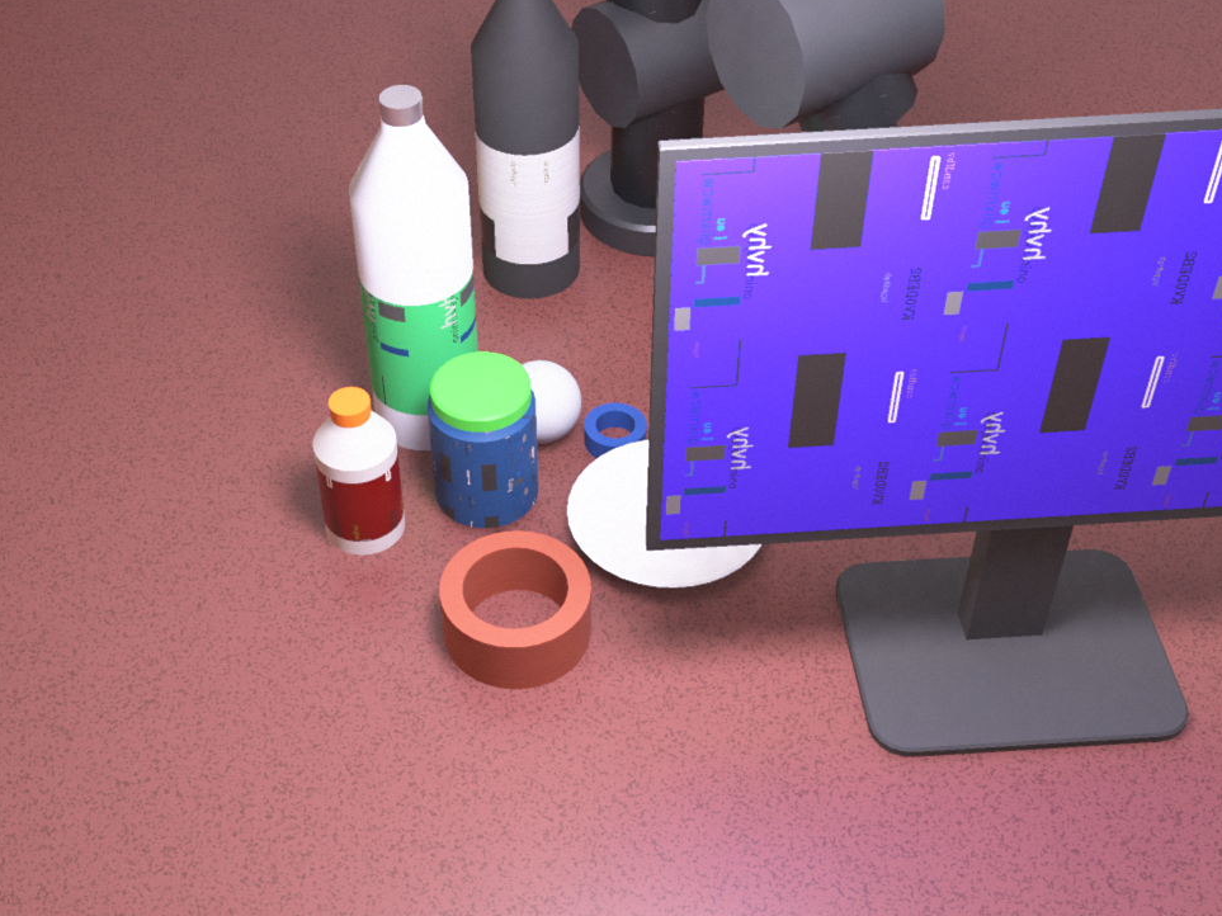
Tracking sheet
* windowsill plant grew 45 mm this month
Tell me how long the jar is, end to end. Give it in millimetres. Probably 135 mm.
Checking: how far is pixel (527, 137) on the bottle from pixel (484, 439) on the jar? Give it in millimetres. Around 288 mm, point to point.
